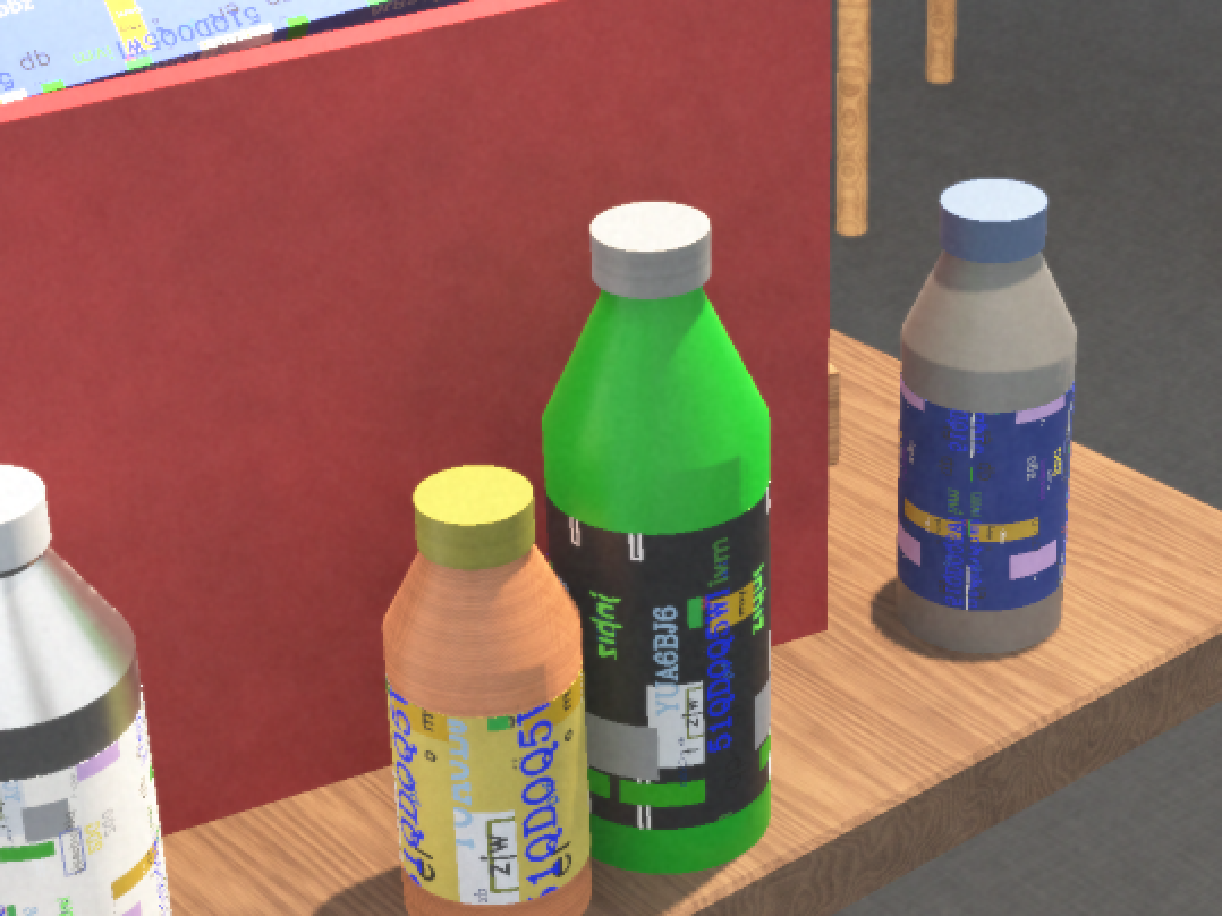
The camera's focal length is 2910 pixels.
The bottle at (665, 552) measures 6 cm across.
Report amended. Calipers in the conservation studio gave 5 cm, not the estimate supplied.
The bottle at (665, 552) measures 5 cm across.
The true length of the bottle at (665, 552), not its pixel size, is 16 cm.
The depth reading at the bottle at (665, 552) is 64 cm.
